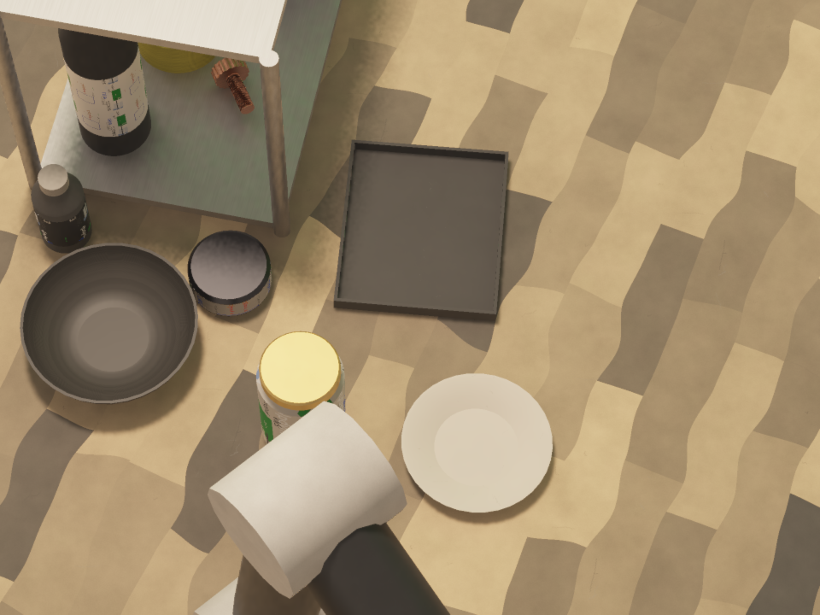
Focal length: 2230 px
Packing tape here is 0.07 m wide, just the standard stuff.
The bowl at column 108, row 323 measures 0.18 m across.
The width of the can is 0.08 m.
